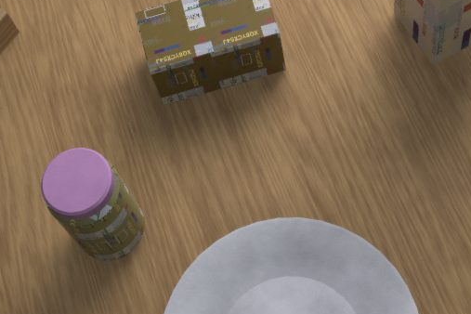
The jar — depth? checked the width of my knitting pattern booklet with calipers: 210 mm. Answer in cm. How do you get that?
Real size ≈ 6.1 cm
Edge pixels: (65, 229), (121, 179)
Apparent size = sqrt((121 - 65)^2 + (229 - 179)^2) = 75 px
Focal length ≈ 970 px
Depth = focal length * real size / apparent size = 970 * 6.1 / 75 = 78.9 cm
